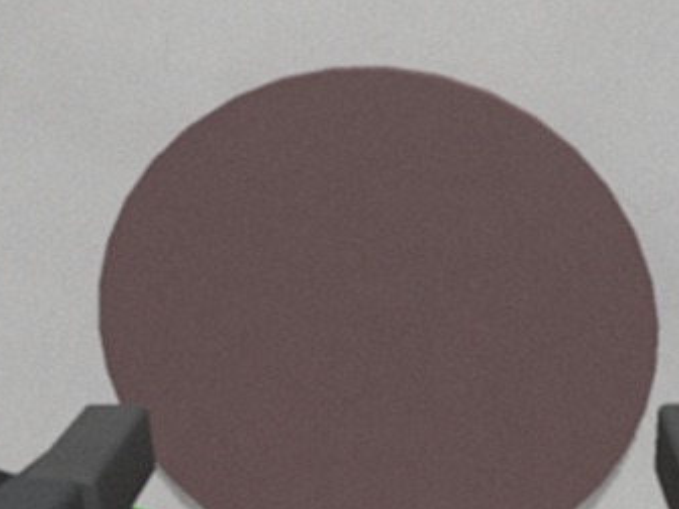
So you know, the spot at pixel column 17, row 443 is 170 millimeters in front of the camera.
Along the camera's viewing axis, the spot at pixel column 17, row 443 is 170 millimeters out.
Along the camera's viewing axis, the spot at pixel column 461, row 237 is 132 millimeters out.
